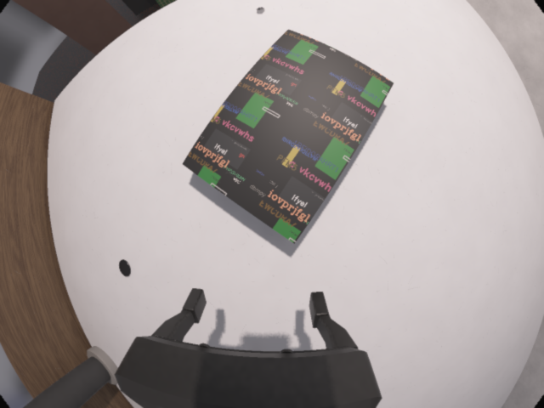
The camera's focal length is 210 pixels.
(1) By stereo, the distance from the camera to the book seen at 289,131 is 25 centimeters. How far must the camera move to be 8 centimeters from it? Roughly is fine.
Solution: 17 centimeters
